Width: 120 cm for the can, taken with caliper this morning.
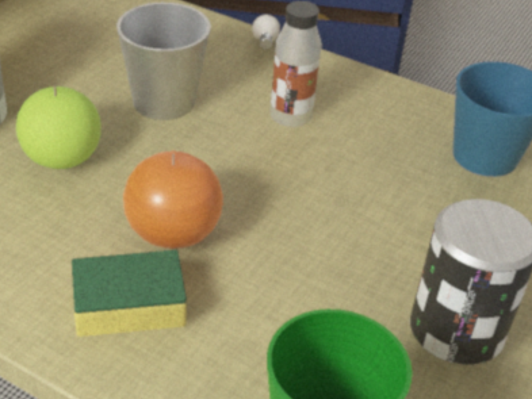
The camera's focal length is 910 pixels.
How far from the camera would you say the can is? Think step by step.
120 cm can't be right, so I'll go by the picture.
Physical size: about 7.1 cm
Endpoints: (423, 263), (520, 299)
Size in pixels = sqrt((520 - 423)^2 + (299 - 263)^2) = 103 px
Distance from the camera = focal length * physical size / size in pixels = 910 * 7.1 / 103 = 62.7 cm
